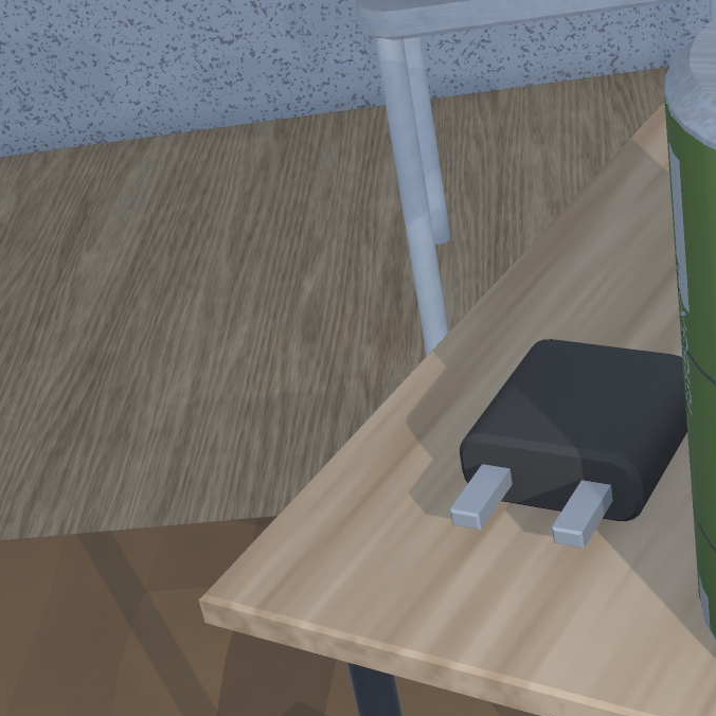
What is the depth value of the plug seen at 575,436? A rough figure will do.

I'd estimate 35 centimeters.

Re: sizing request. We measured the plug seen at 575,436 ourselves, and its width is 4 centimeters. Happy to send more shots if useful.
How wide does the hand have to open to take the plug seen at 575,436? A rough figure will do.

I'll go with the given 4 centimeters.

